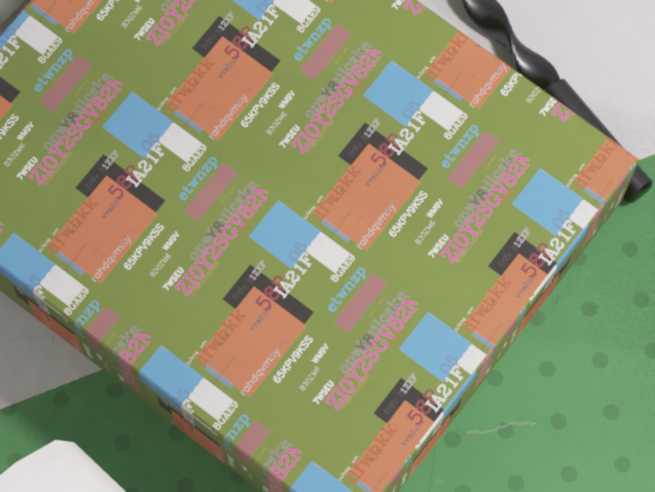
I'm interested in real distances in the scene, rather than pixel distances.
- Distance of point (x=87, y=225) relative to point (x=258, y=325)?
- 7.1 cm
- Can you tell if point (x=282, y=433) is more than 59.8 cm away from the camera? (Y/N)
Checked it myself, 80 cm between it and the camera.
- Y
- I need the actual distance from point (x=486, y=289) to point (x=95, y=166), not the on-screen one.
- 14.5 cm
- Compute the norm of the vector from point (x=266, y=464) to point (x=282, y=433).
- 1.2 cm
